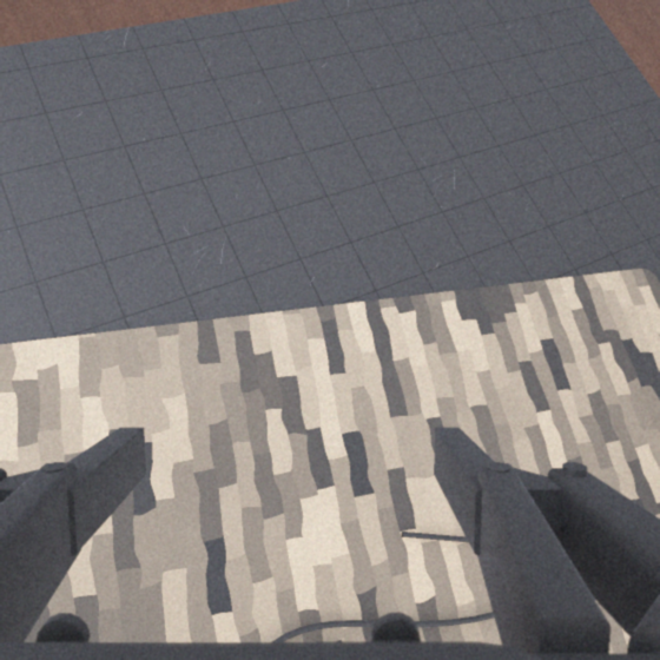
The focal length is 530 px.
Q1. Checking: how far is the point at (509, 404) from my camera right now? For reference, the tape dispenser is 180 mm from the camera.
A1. 325 mm

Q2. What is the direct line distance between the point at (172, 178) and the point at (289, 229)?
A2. 79 mm

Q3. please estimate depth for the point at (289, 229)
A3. 337 mm

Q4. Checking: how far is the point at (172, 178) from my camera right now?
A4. 332 mm

